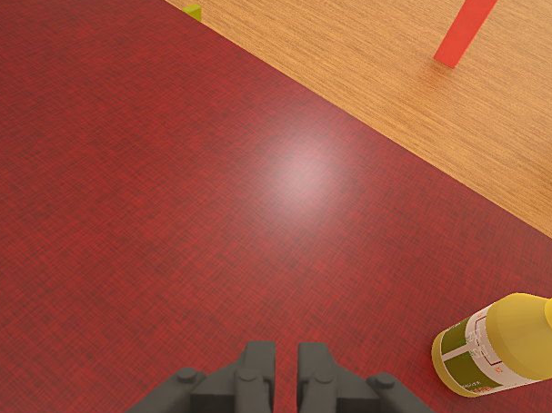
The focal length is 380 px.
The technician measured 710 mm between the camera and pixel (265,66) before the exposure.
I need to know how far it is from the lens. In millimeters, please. 710
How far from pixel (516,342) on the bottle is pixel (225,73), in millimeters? 589
